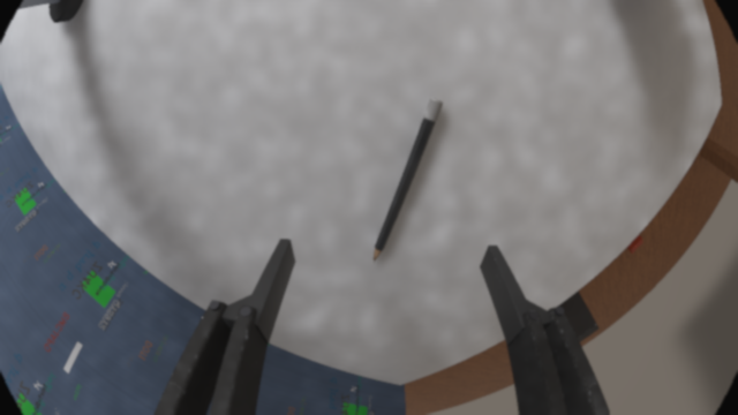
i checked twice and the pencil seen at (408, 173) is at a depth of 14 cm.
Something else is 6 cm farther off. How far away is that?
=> 20 cm
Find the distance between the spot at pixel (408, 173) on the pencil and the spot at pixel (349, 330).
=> About 18.9 cm
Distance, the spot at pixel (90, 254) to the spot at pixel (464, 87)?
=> About 40.6 cm
